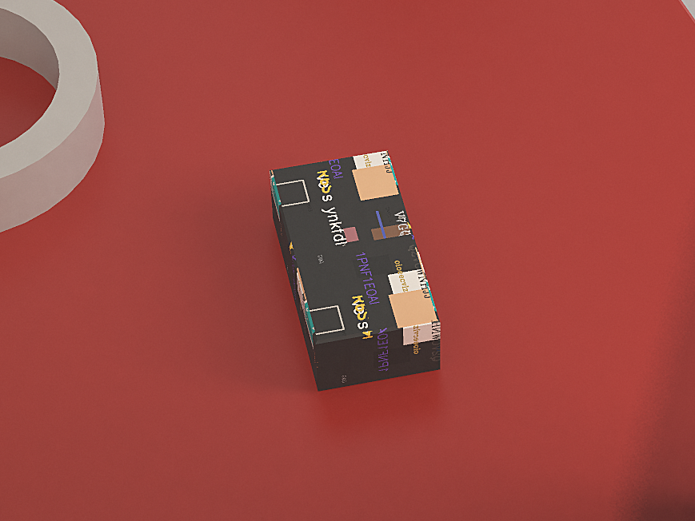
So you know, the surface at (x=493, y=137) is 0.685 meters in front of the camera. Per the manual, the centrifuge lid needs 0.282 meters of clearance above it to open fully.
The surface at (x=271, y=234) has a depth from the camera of 0.665 meters.
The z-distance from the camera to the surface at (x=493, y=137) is 0.685 meters.
